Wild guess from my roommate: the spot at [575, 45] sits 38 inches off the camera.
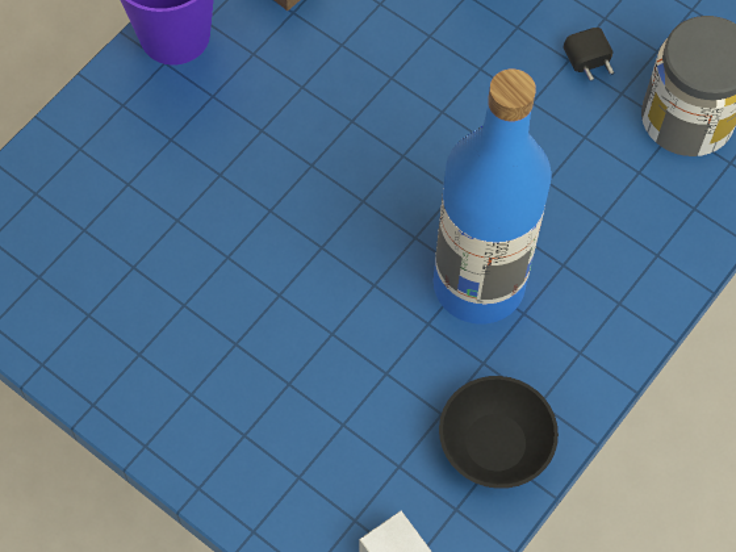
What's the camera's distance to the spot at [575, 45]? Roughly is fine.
about 56 inches
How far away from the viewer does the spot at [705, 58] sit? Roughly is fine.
about 52 inches
